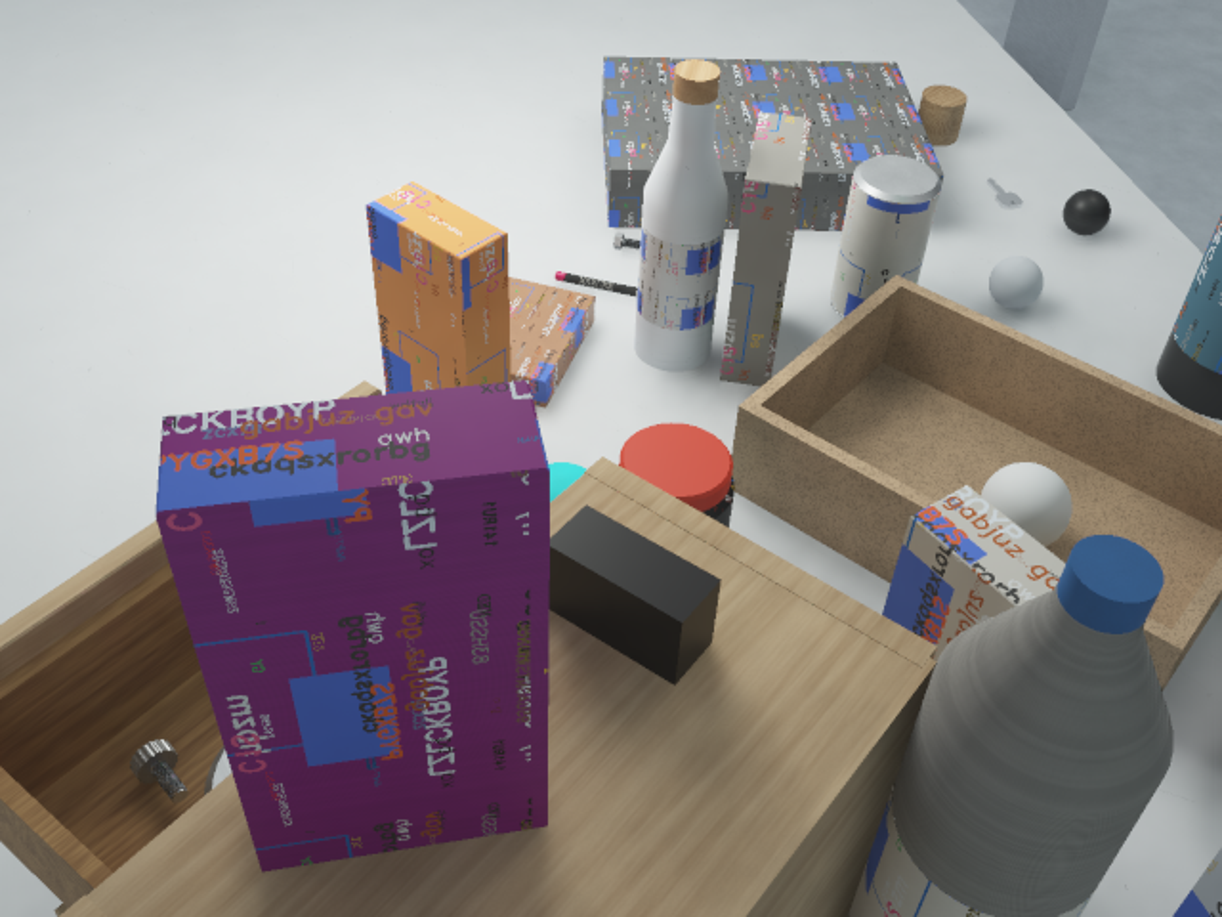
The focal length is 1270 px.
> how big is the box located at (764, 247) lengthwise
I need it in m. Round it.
approximately 0.2 m
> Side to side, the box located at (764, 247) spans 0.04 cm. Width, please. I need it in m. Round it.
It looks closer to 0.04 m, so I'd double-check that 0.04 cm.
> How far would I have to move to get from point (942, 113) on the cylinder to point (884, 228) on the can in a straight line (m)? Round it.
approximately 0.32 m
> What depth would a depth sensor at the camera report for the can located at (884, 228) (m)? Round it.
approximately 0.95 m
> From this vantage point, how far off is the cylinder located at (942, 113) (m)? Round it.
approximately 1.21 m
